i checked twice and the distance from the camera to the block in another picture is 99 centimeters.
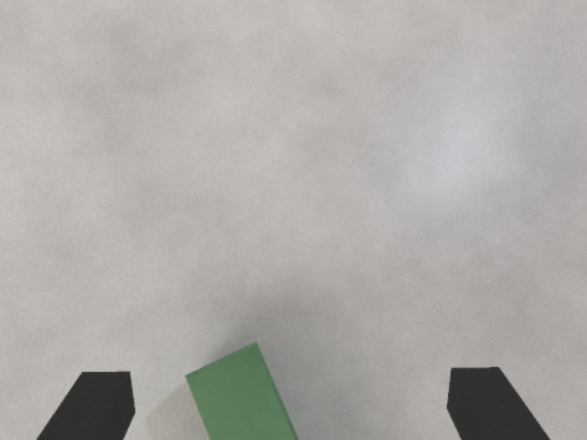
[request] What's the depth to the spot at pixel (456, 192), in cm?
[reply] Its depth is about 18.2 centimeters.
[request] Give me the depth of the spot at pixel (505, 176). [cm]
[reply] Somewhere near 18.5 centimeters.
